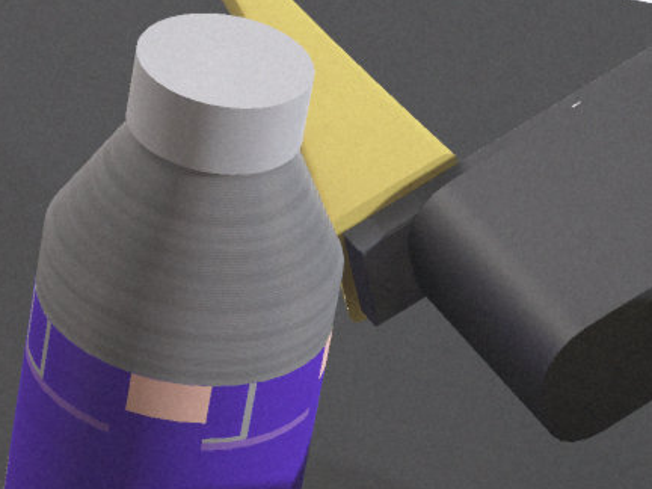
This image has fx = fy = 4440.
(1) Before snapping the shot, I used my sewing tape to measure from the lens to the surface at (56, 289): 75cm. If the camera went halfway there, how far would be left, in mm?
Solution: 375
